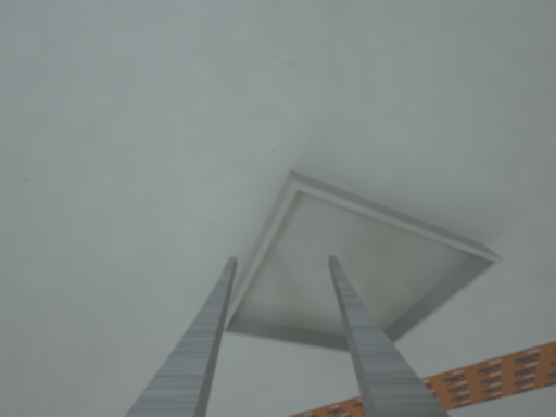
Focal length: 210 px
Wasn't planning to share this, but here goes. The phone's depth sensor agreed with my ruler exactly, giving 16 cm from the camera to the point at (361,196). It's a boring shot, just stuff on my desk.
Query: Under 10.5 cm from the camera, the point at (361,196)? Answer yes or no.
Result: no
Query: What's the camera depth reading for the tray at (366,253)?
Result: 18.8 cm
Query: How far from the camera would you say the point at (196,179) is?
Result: 14.5 cm
